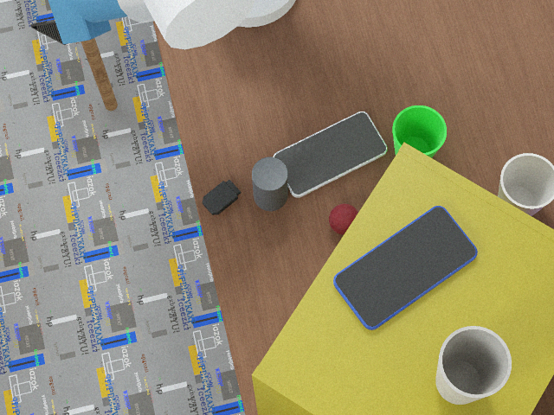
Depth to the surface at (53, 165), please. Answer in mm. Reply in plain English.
Measured from the camera, the surface at (53, 165) is 2496 mm away.

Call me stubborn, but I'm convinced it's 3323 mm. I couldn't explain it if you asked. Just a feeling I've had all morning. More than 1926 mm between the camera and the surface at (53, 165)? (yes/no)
yes

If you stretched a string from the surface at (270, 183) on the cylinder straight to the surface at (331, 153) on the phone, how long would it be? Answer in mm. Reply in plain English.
Measured in 3D, the distance from the surface at (270, 183) on the cylinder to the surface at (331, 153) on the phone is 127 mm.

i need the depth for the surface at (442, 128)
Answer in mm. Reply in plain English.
The distance between the lens and the surface at (442, 128) is 1440 mm.

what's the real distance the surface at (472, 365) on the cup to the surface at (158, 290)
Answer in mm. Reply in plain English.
From the surface at (472, 365) on the cup to the surface at (158, 290) it is 1355 mm.

